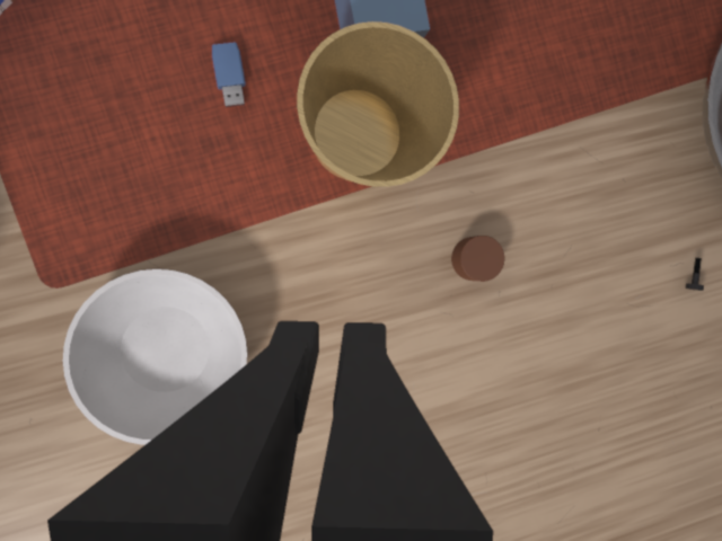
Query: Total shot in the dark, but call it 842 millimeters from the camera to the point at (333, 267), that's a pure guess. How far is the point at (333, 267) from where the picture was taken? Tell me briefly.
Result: About 423 millimeters.
